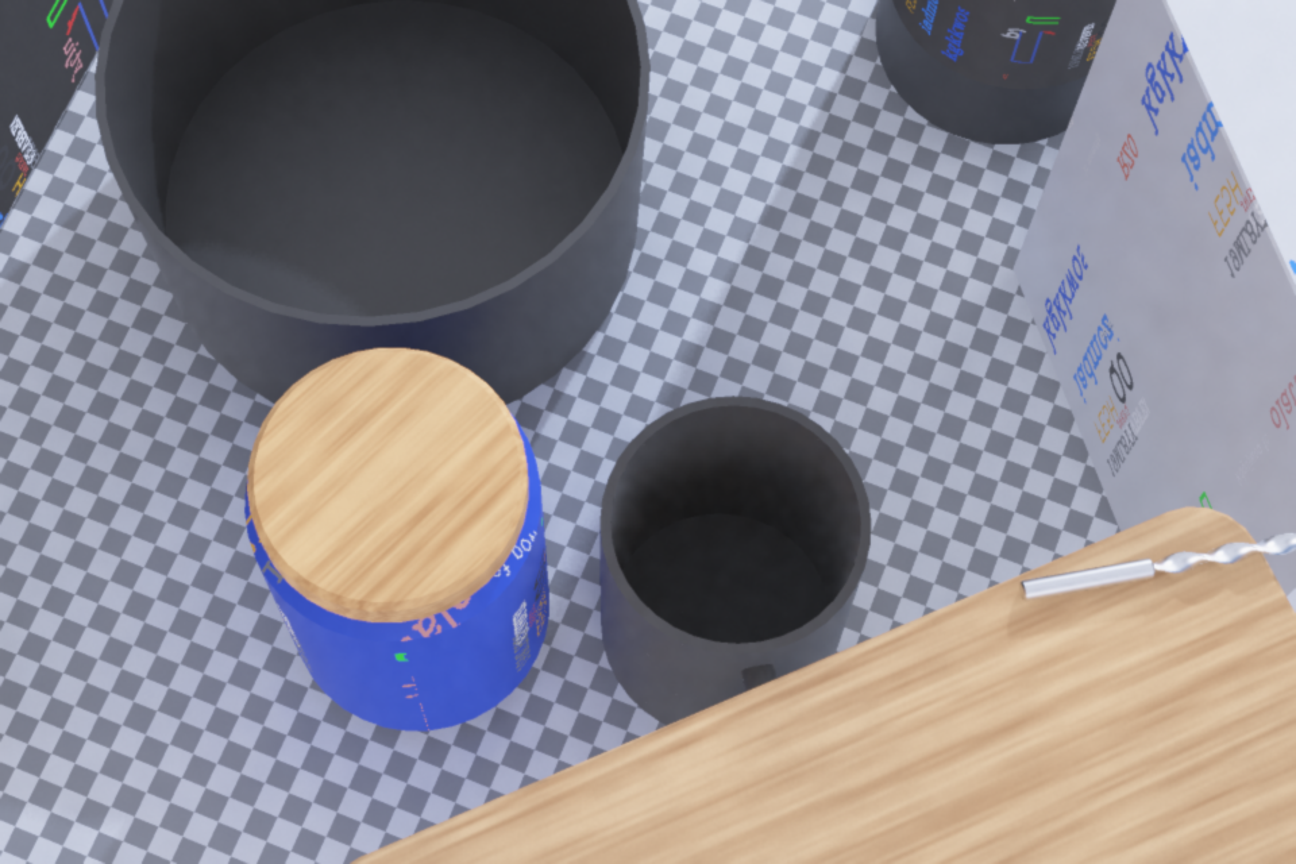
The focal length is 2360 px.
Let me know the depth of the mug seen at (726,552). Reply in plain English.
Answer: Estimated at 30.2 inches.
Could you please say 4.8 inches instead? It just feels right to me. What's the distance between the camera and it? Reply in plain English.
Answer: 30.2 inches.
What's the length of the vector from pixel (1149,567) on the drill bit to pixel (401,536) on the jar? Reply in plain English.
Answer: Around 8.5 inches.
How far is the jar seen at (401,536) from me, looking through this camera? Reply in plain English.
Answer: 24.9 inches, roughly.
